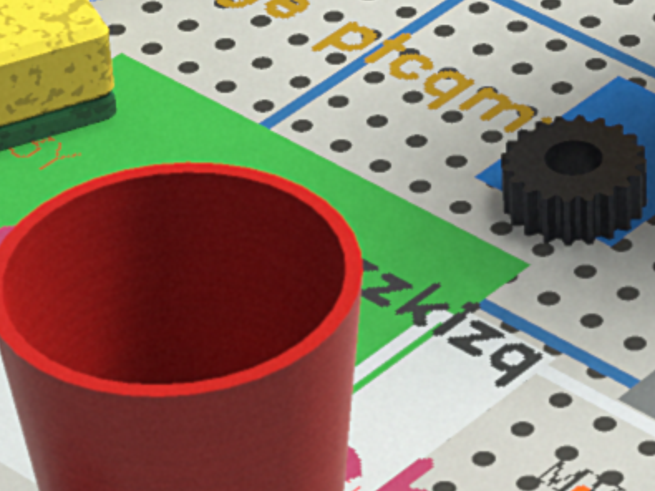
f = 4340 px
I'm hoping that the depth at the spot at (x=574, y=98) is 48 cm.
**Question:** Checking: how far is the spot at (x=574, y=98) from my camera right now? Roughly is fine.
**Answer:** about 96 cm

